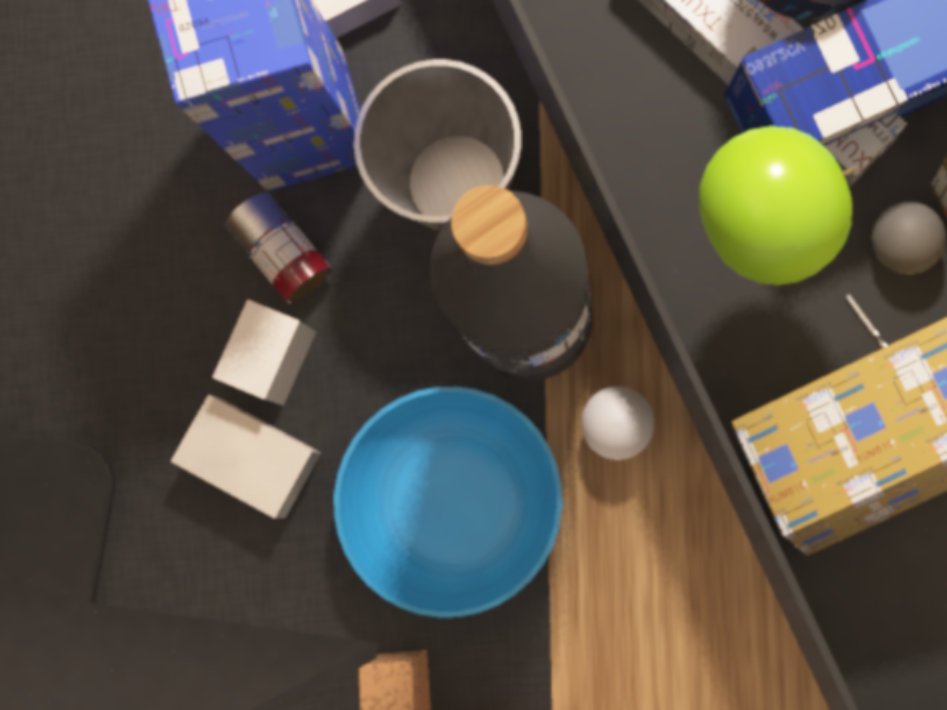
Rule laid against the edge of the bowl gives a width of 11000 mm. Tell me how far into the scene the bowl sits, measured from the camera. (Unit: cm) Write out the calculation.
11000 mm can't be right, so I'll go by the picture.
Physical size: about 13.0 cm
Edges: (334, 501), (560, 501)
Size in pixels = 560 - 334 = 226 px
Focal length: about 1490 px
Depth = focal length * physical size / size in pixels = 1490 * 13.0 / 226 = 85.7 cm
